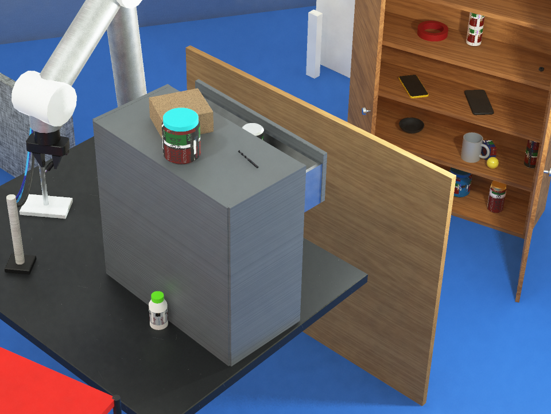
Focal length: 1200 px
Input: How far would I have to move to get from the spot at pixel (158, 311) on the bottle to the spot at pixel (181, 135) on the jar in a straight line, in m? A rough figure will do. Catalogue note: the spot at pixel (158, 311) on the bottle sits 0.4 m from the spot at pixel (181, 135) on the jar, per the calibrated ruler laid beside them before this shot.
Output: 0.4 m.
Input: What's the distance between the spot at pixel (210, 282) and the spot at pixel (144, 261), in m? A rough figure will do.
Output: Roughly 0.2 m.
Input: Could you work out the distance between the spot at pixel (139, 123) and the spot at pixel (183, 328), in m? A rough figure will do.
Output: Roughly 0.4 m.
